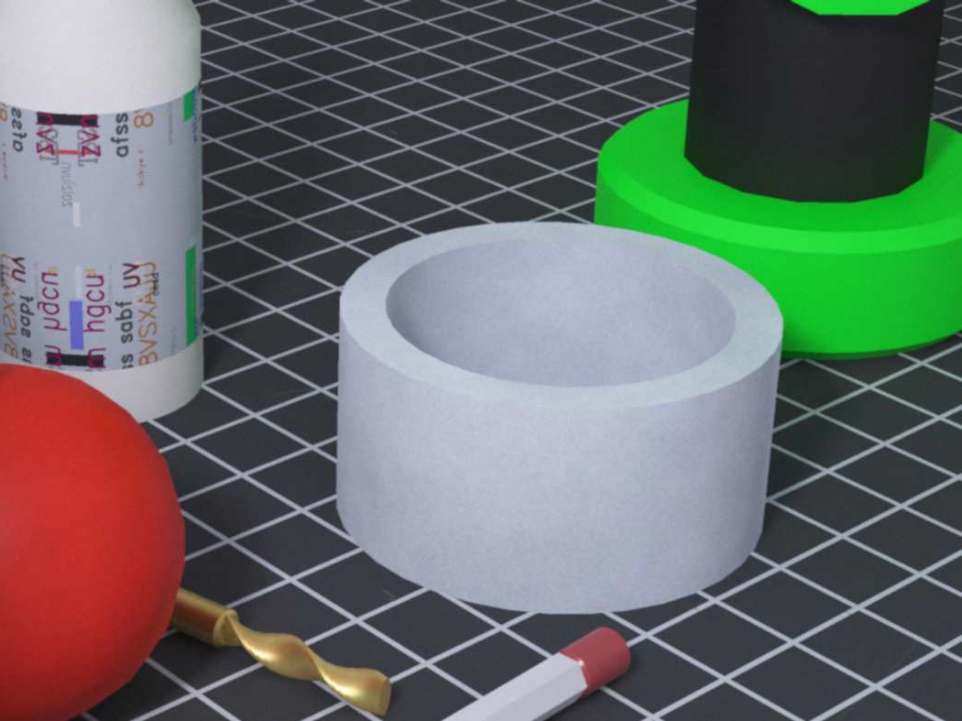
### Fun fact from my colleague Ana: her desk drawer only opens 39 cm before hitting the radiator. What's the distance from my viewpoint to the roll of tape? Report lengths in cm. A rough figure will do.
51

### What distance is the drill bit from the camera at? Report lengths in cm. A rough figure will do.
50

